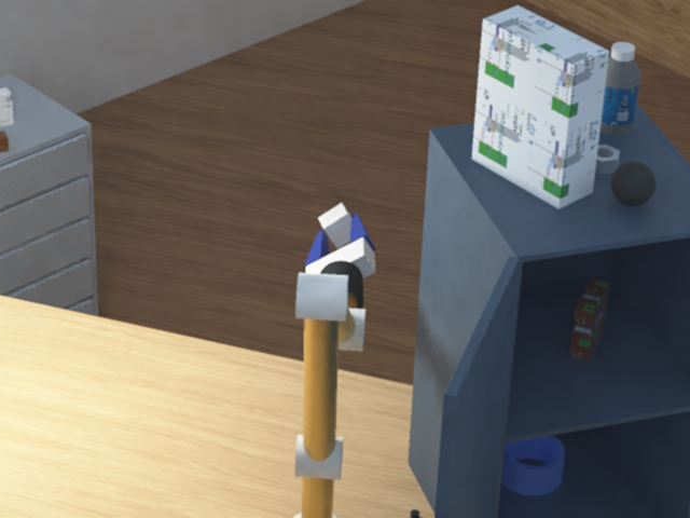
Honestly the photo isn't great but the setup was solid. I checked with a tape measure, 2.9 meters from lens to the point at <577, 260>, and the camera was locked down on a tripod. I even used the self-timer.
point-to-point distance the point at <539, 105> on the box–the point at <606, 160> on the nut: 0.15 meters
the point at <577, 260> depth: 2.9 meters
